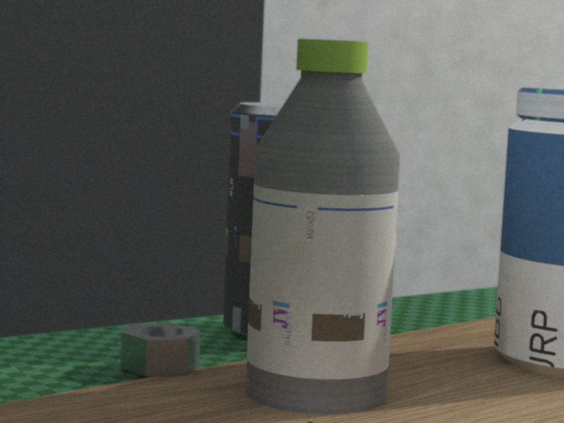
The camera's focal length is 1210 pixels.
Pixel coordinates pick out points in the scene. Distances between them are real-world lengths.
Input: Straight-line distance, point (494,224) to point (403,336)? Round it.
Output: 275 centimeters.
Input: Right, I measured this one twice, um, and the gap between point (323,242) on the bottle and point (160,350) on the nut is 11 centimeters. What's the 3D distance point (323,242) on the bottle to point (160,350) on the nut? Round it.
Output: 11 centimeters.
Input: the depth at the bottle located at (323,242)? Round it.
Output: 52 centimeters.
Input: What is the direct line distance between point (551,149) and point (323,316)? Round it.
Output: 16 centimeters.
